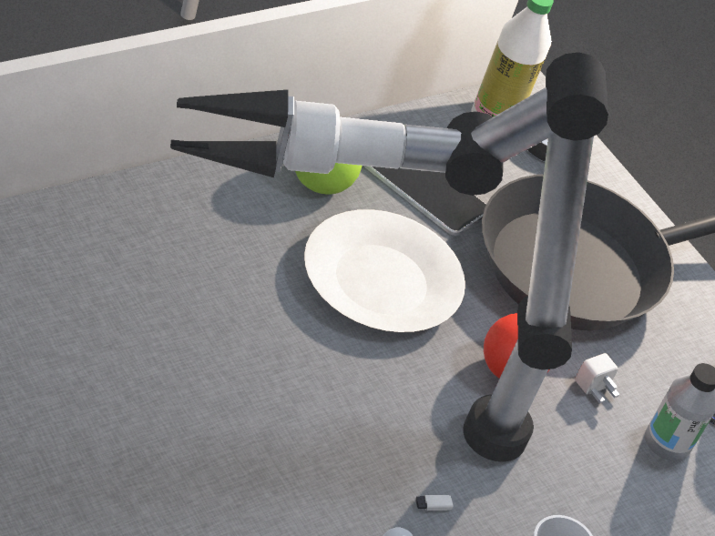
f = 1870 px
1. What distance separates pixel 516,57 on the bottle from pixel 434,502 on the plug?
Roughly 0.6 m
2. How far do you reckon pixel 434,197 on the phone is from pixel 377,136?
Roughly 0.5 m
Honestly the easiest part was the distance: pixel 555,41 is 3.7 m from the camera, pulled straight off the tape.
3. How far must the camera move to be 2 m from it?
1.7 m
